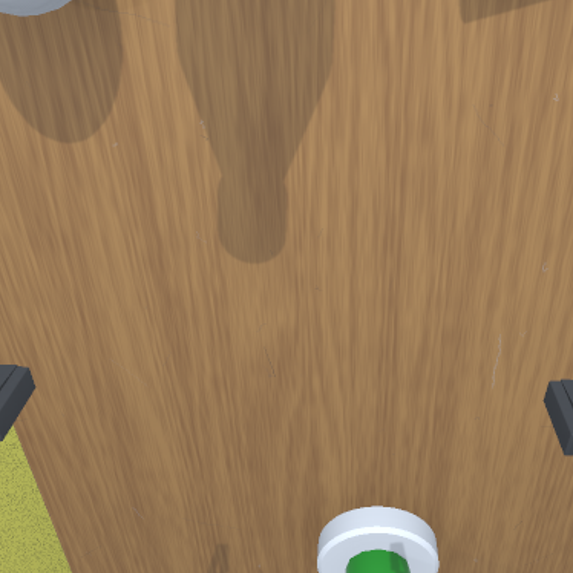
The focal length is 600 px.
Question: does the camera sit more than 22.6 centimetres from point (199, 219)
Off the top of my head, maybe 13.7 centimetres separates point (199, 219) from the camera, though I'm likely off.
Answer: Yep.

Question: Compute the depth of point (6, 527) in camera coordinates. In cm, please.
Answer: 96.6

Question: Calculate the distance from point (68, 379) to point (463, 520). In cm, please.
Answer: 29.1

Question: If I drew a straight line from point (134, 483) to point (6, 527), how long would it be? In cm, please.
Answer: 66.3

